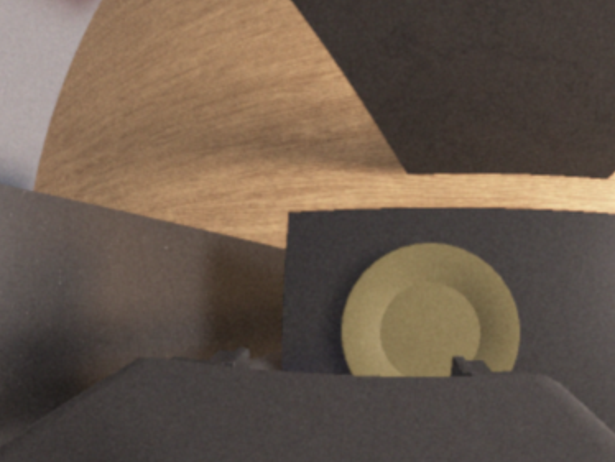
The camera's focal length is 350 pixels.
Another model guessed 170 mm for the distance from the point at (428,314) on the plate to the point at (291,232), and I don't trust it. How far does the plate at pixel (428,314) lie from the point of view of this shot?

385 mm

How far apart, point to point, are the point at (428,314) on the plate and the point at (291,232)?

219 mm

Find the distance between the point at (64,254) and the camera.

468 mm

